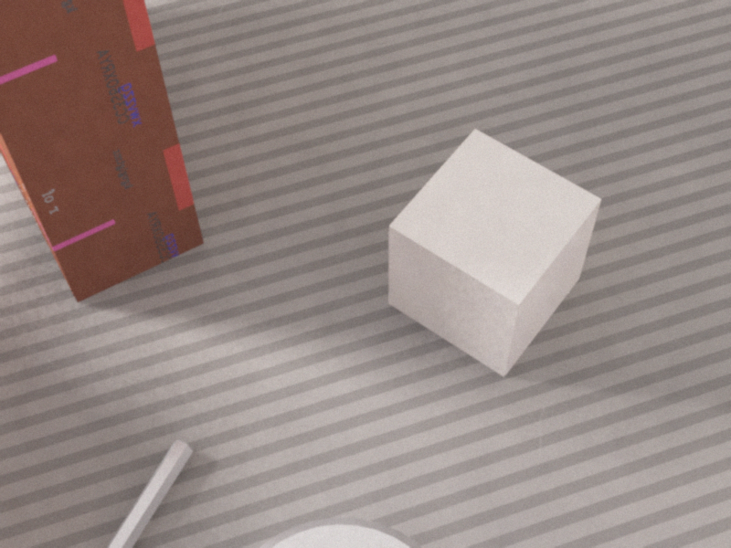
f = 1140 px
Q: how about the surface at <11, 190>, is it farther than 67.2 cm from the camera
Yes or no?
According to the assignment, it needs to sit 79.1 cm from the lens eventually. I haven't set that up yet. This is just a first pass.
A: No.
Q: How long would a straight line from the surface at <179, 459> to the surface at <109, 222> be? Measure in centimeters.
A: Roughly 9.7 cm in a straight line.
